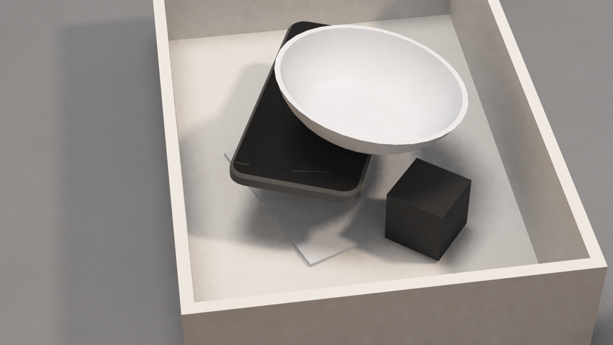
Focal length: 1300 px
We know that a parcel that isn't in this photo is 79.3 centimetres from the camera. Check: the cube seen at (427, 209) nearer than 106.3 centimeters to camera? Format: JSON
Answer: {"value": true}
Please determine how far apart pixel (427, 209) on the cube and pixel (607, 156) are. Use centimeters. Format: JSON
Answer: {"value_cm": 14.5}
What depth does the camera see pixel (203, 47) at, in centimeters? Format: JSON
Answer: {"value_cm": 84.8}
